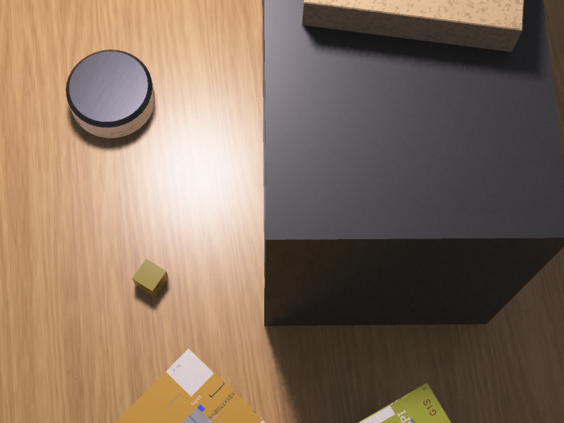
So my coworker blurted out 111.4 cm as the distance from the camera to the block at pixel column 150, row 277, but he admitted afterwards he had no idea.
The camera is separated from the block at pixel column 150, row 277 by 89.4 cm.
